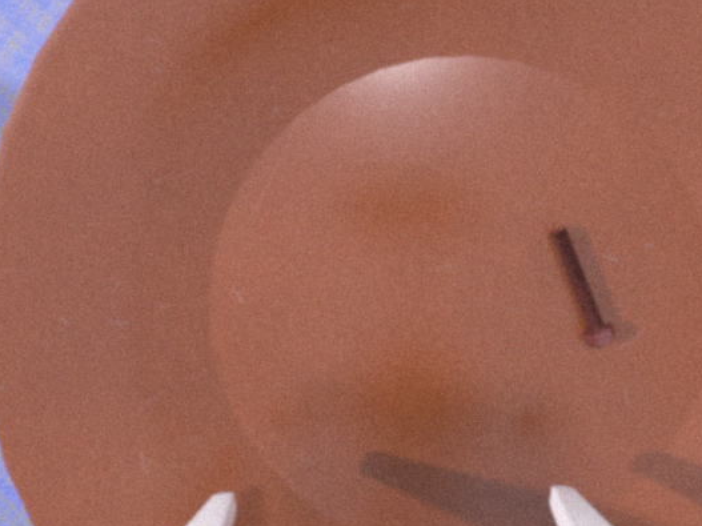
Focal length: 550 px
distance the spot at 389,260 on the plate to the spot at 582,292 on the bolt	0.05 m
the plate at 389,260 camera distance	0.13 m
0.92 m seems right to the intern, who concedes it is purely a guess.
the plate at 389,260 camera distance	0.13 m
